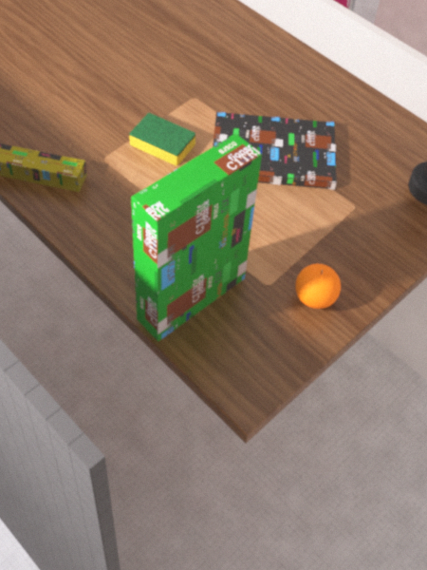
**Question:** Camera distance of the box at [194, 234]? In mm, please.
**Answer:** 1140 millimetres

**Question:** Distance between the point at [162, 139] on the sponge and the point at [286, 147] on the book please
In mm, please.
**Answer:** 240 millimetres

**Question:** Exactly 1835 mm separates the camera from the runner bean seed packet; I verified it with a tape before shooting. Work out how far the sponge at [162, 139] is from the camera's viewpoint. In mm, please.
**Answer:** 1514 millimetres

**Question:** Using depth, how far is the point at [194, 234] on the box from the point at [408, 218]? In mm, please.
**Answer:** 516 millimetres

